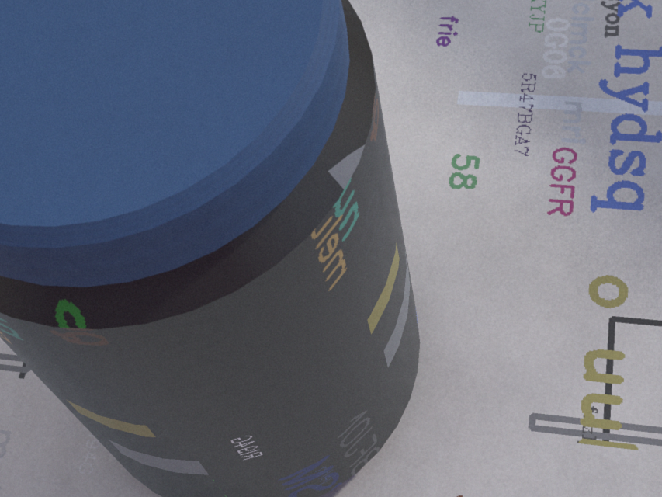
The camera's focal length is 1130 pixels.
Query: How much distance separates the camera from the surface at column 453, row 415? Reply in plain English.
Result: Roughly 24.9 cm from the viewpoint.
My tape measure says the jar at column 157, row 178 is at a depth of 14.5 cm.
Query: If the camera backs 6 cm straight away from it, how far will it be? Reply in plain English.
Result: That would be 20.5 cm.
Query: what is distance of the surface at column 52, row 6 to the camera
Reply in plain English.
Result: 16.2 cm.
